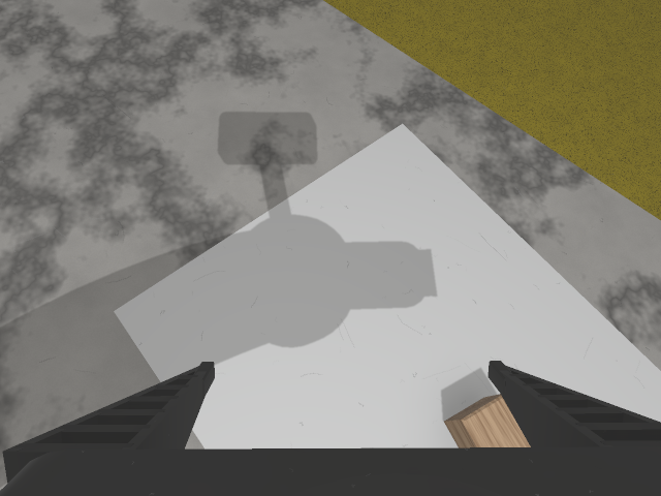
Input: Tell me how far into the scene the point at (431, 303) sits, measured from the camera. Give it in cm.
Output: 32.1 centimeters
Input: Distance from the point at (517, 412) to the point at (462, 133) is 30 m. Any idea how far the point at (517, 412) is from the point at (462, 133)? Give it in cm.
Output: It looks closer to 30 centimeters, so I'd double-check that 30 m.
